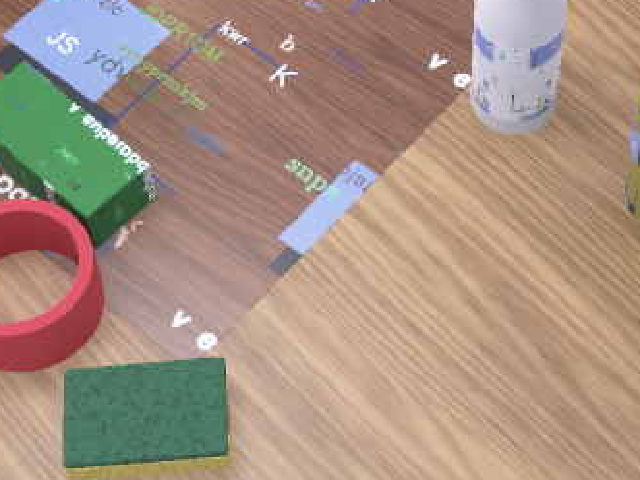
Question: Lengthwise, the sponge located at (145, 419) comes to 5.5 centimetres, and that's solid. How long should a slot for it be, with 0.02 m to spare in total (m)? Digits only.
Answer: 0.075

